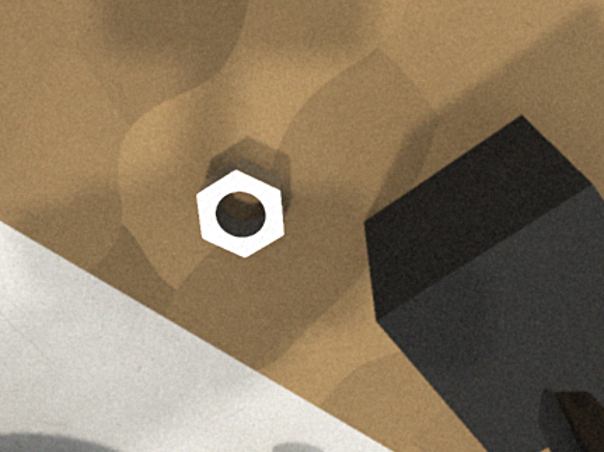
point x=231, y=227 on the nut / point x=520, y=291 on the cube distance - 9.6 cm.
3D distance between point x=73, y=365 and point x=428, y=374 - 14.3 cm.
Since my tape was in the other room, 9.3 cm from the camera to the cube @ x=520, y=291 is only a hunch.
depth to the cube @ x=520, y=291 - 16.6 cm.
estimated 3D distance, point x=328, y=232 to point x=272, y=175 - 2.9 cm.
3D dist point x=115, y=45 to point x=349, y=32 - 7.2 cm.
